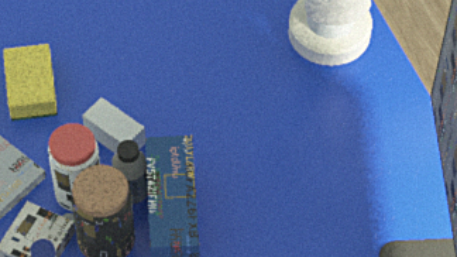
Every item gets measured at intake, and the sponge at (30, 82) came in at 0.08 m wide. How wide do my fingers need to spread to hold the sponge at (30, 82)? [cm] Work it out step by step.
Physical size = 8.0 cm (your figure)
So the width is 8.0 cm.
